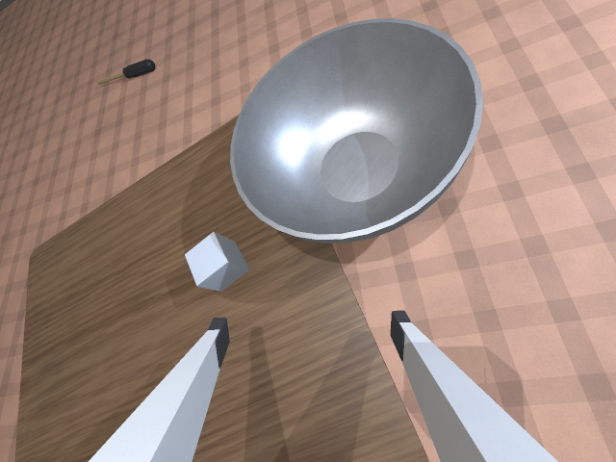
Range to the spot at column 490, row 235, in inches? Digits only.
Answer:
7.3
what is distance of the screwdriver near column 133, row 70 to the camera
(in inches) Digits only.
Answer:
15.4
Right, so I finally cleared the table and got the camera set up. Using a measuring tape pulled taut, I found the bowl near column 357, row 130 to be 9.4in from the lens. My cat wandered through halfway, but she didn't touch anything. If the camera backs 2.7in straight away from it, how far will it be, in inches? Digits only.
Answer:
12.1
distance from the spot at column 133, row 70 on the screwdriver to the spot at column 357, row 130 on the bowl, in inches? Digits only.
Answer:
13.1
